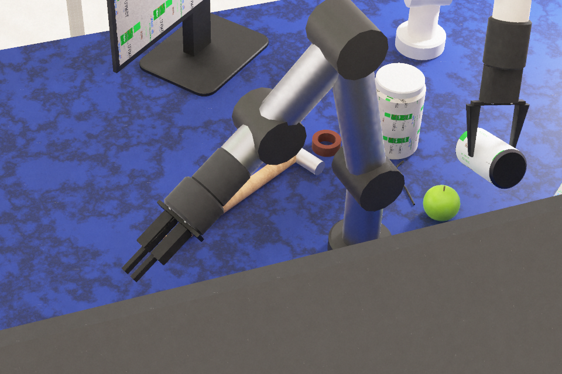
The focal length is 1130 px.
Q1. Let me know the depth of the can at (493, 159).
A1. 1.75 m

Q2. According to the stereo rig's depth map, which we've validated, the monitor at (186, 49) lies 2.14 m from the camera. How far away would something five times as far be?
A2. 10.7 m

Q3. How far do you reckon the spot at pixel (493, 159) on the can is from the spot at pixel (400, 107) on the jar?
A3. 0.2 m

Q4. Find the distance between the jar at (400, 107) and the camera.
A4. 1.87 m

